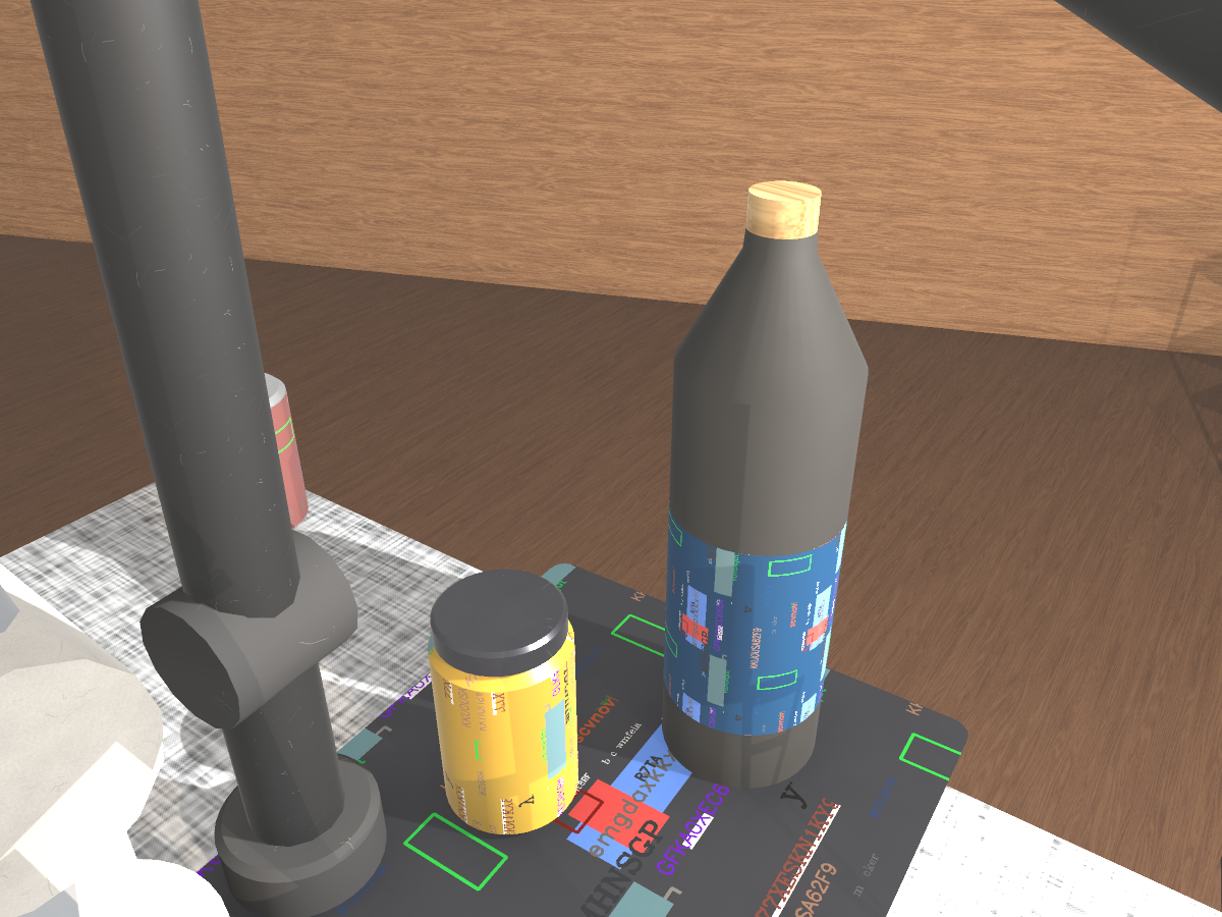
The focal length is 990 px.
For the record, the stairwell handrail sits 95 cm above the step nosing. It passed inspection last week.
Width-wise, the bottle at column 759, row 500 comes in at 8.4 cm.
